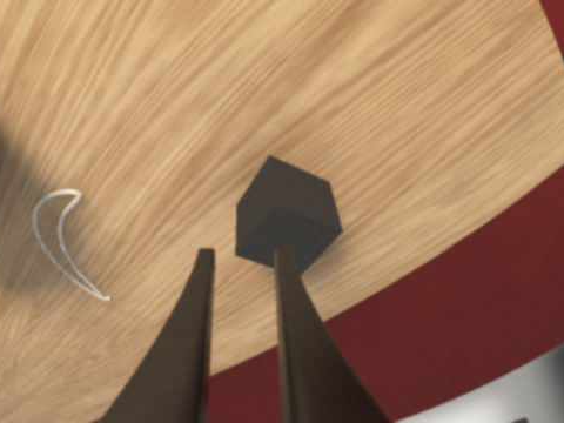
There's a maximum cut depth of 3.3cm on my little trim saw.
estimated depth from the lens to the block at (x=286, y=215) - 19.8cm
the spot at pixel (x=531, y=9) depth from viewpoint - 16.6cm
